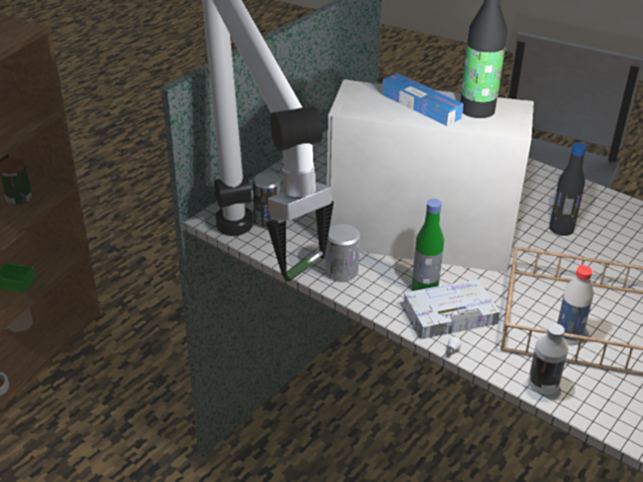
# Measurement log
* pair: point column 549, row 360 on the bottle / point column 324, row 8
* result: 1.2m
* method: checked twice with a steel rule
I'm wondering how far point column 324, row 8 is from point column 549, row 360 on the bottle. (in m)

1.2m

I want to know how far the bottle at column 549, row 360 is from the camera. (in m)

roughly 1.9m

